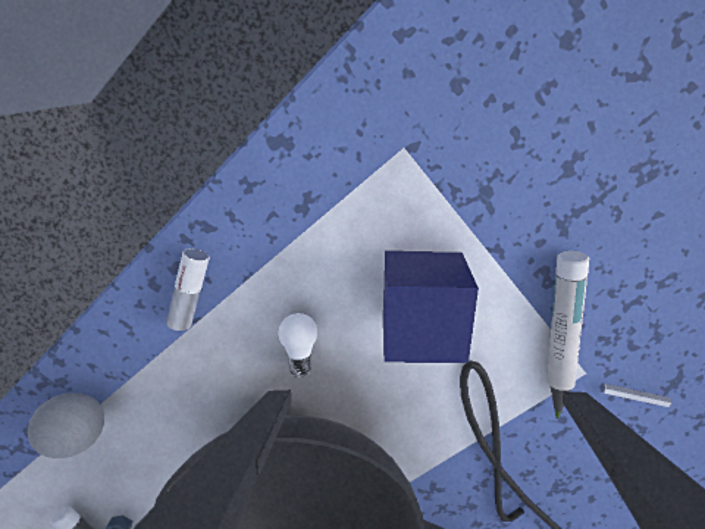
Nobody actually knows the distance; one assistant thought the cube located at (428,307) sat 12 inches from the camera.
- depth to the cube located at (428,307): 9 inches
